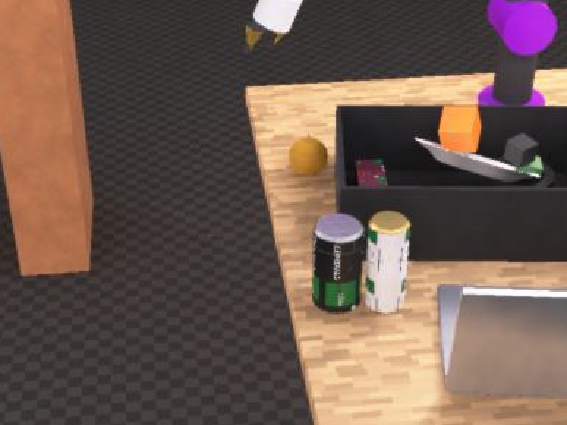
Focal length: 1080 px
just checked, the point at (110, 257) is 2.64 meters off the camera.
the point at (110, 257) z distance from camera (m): 2.64
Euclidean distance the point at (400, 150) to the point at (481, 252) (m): 0.25
